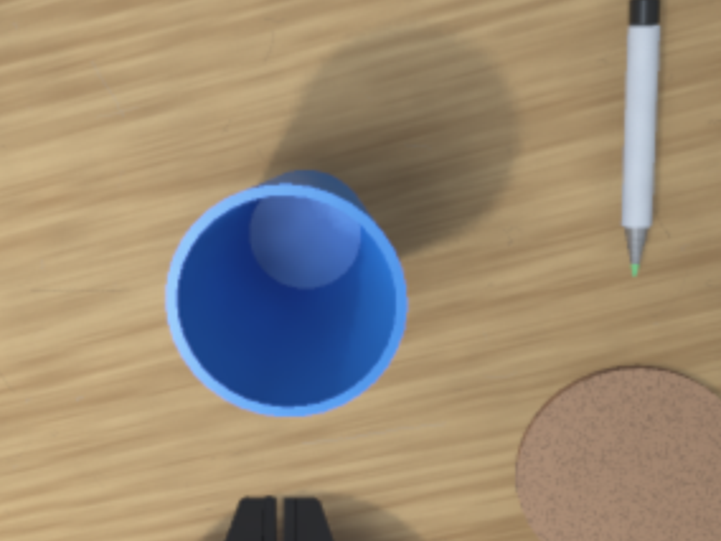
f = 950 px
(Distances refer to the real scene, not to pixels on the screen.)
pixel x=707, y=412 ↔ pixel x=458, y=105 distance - 15 centimetres
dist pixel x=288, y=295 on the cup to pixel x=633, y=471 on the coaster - 15.1 centimetres
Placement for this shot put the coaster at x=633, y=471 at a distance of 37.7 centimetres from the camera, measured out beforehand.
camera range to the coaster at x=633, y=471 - 37.7 centimetres
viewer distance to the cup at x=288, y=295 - 35 centimetres
